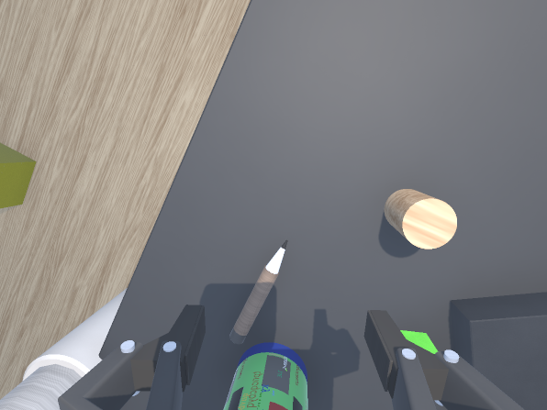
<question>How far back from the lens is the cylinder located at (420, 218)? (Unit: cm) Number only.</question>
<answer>21.4</answer>
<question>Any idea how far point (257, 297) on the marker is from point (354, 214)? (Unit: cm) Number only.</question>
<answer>11.2</answer>
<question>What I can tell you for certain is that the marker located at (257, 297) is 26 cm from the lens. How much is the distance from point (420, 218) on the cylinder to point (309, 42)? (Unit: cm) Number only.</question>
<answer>15</answer>
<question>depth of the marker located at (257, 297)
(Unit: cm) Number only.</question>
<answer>26</answer>
